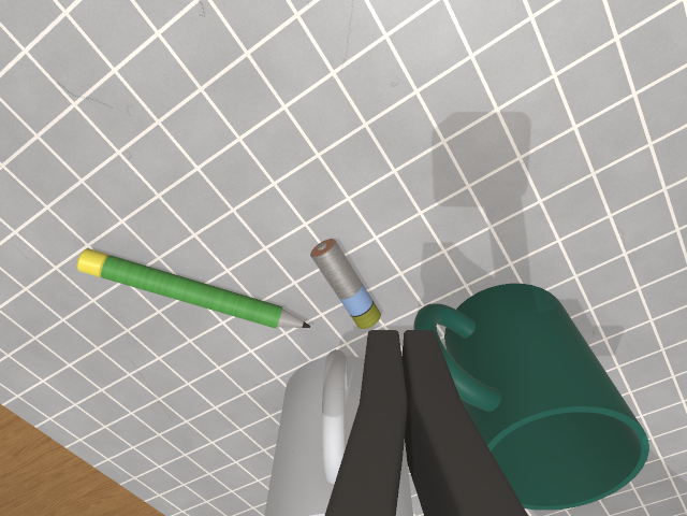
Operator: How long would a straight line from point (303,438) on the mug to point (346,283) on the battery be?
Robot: About 0.079 m.
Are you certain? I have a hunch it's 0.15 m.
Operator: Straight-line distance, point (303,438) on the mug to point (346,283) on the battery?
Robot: About 0.079 m.
